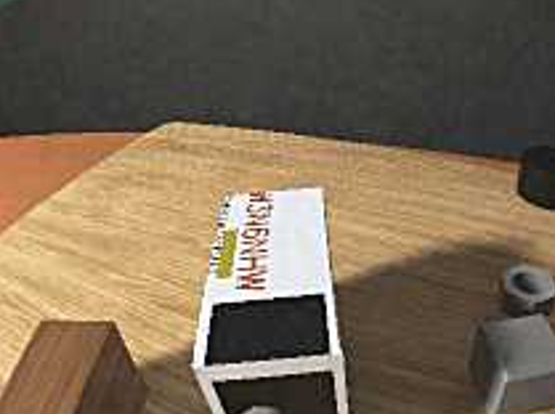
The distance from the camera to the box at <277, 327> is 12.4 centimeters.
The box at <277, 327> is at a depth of 12.4 centimeters.
